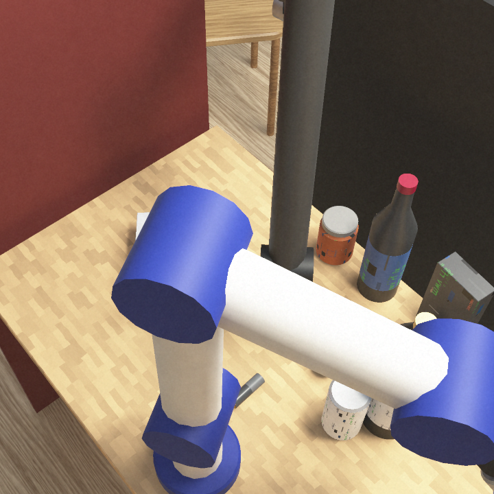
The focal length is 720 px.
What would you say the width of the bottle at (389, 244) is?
0.074 metres

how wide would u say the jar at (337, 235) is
0.069 metres

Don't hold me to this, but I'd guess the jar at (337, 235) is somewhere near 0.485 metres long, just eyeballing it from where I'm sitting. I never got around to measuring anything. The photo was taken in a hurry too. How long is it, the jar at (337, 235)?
0.115 metres

